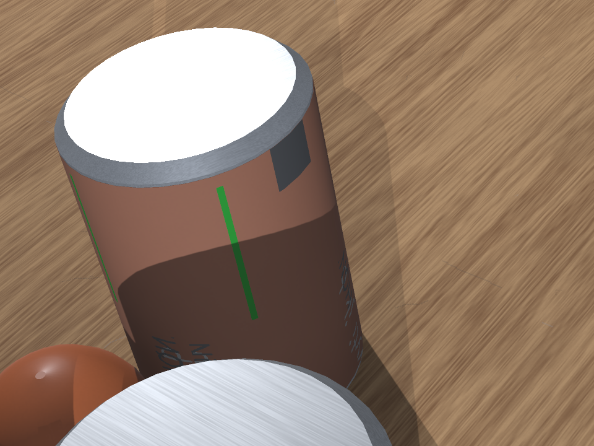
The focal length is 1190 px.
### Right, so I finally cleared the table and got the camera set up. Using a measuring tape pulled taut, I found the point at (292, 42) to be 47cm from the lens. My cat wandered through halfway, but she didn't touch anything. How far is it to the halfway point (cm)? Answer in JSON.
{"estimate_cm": 23.5}

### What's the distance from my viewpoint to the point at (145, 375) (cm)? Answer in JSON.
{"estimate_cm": 31.3}

